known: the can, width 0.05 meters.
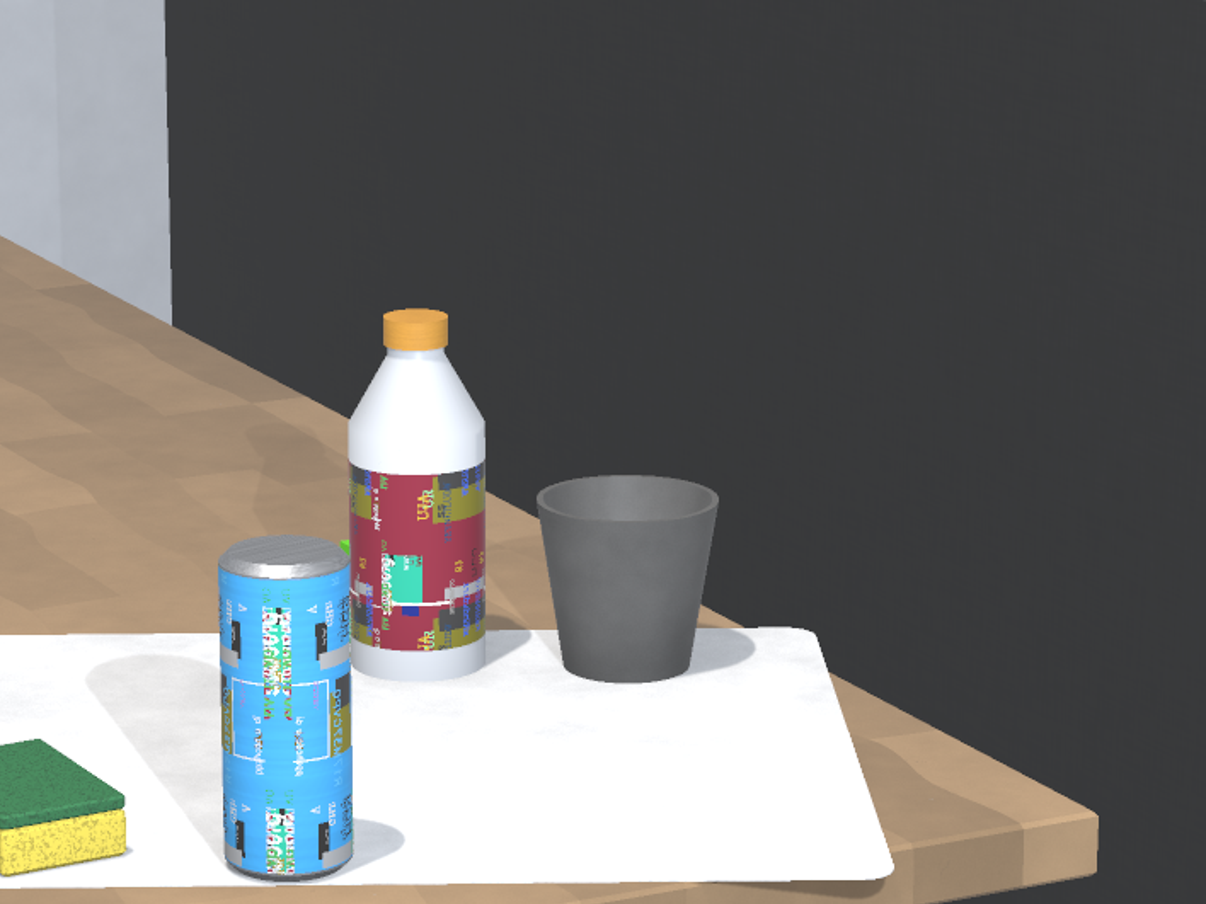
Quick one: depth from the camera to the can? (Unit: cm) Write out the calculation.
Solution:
Physical size = 5.0 cm (from the question)
Edges: (221, 709), (349, 707)
Apparent size = sqrt((349 - 221)^2 + (709 - 707)^2) = 128 px
Focal length: about 4310 px
Distance = focal length * physical size / apparent size = 4310 * 5.0 / 128 = 168.4 cm
